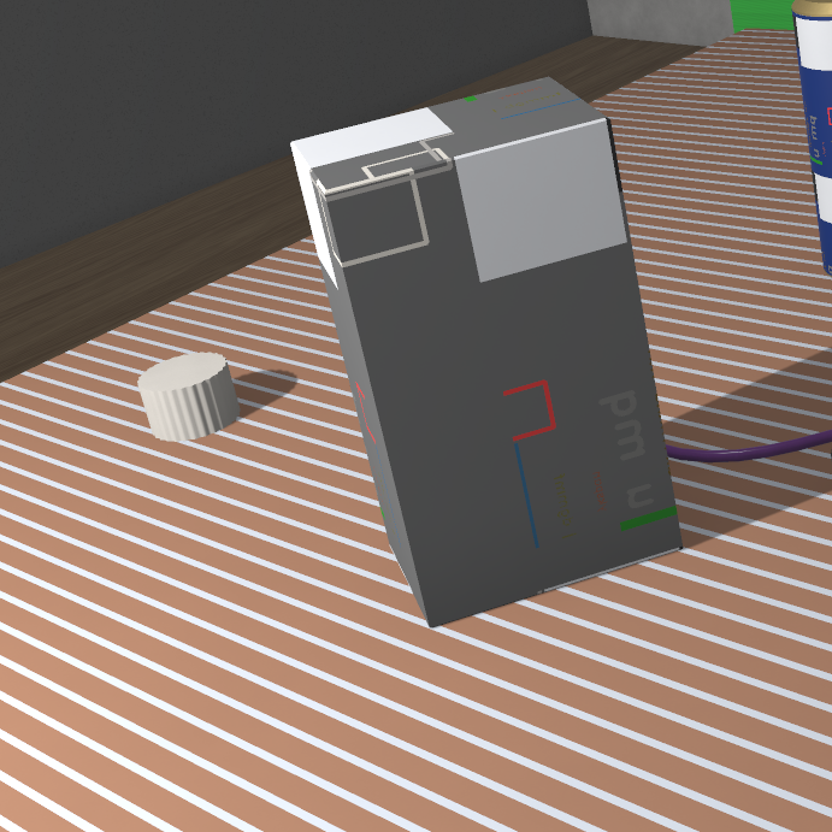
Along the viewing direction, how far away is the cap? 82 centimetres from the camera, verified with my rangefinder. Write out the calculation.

Depth ≈ 82.0 cm (as stated)
Answer: 82.0 cm
